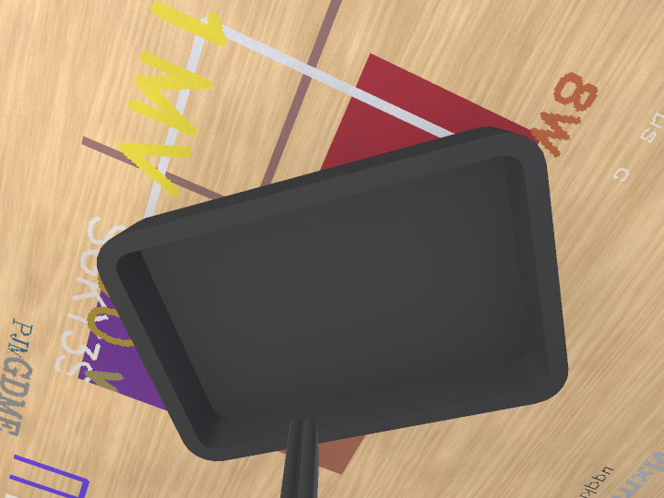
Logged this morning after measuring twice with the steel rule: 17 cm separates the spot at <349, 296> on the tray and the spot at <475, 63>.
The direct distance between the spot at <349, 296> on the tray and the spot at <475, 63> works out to 17 cm.
